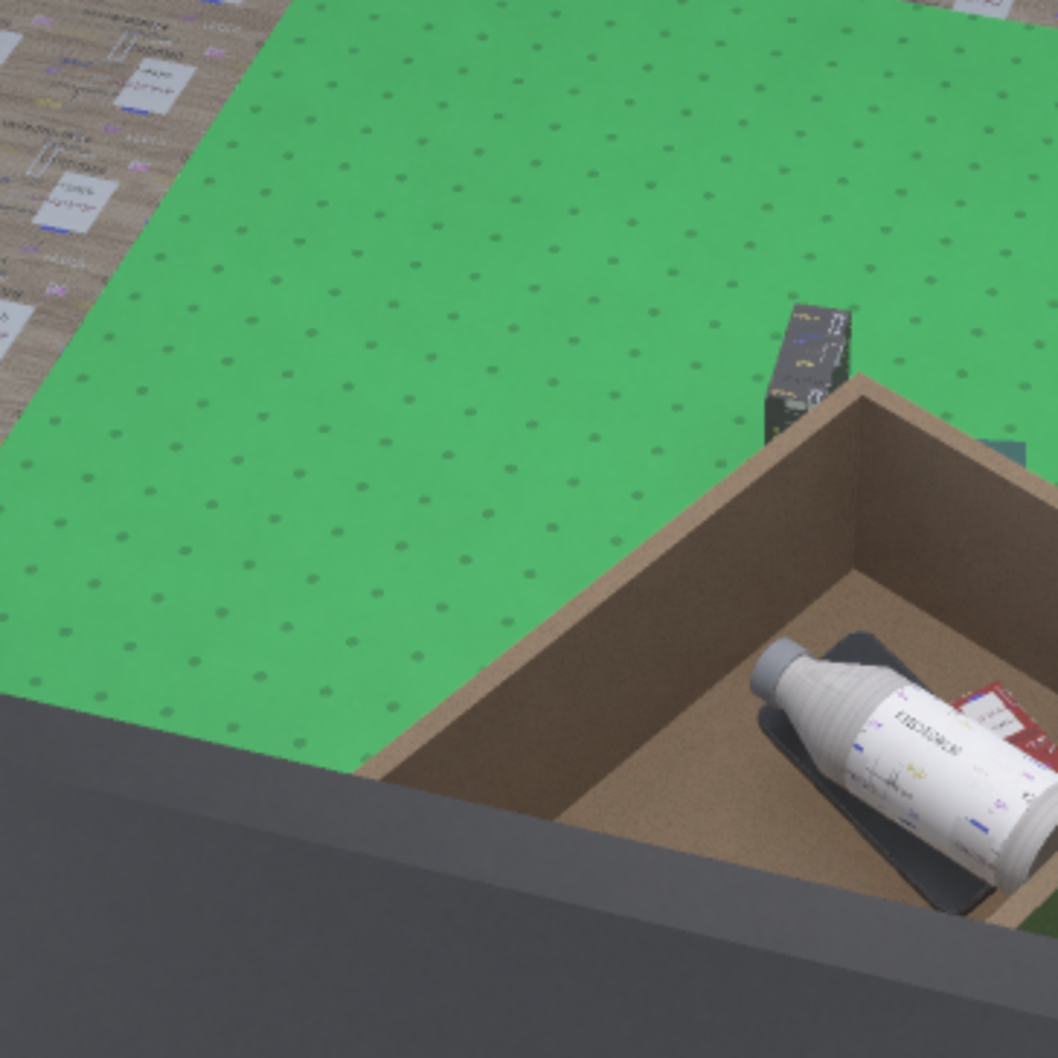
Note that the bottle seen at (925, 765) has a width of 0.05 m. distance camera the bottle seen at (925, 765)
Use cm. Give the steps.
Physical size ≈ 5.0 cm (given)
Opposite edges: (881, 809), (947, 707)
Size in the image = sqrt((947 - 881)^2 + (809 - 707)^2) = 121 px
Focal length ≈ 3040 px
Depth = focal length * physical size / size in the image = 3040 * 5.0 / 121 = 125.6 cm
